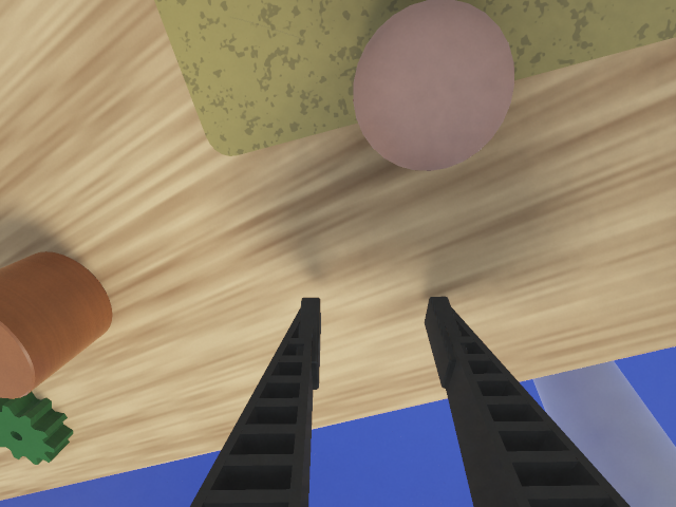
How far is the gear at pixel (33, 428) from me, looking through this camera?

22.8 centimetres

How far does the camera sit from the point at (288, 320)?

17.2 centimetres

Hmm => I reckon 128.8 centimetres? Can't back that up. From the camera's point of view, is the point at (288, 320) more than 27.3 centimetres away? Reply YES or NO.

NO

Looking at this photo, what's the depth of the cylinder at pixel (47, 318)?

15.8 centimetres

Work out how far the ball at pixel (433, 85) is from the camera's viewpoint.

8.1 centimetres

